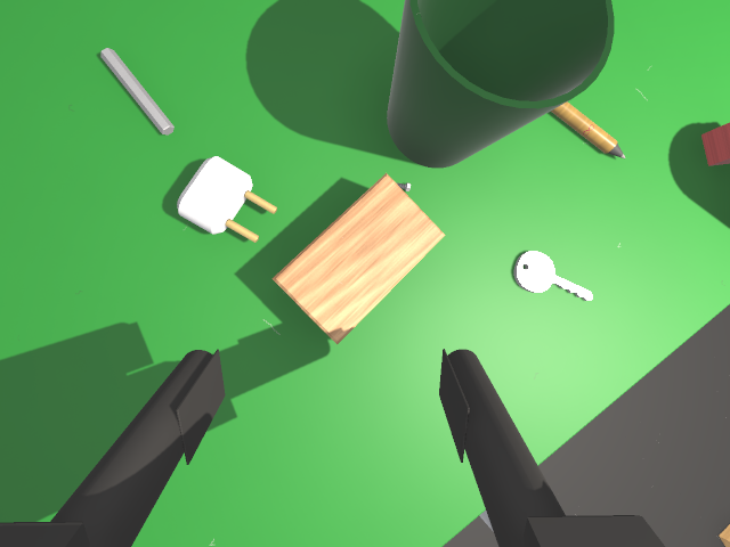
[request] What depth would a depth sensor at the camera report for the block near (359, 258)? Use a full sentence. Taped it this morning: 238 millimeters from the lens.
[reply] Measured from the camera, the block near (359, 258) is 238 millimeters away.
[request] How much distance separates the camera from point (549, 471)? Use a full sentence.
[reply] The distance from the camera to point (549, 471) is 1211 millimeters.
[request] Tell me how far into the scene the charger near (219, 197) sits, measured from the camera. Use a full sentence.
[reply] Seen from the camera, the charger near (219, 197) lies at a depth of 242 millimeters.
